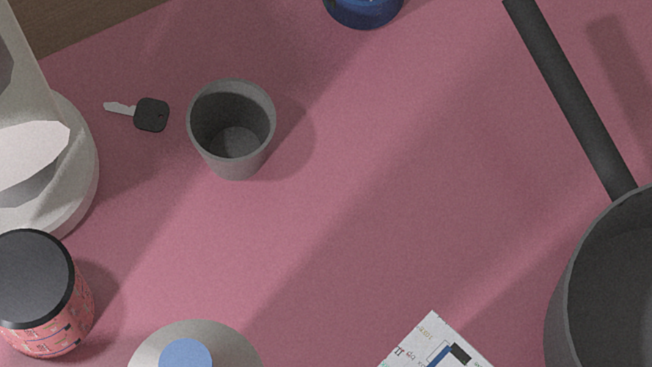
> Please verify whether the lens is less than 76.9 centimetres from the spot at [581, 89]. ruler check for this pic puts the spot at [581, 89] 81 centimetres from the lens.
no
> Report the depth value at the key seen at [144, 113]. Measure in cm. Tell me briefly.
It's 90.1 centimetres away.
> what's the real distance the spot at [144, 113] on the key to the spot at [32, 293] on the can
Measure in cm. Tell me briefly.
Straight line: 15.9 centimetres.
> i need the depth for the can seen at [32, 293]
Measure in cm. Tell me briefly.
It's 78.5 centimetres away.
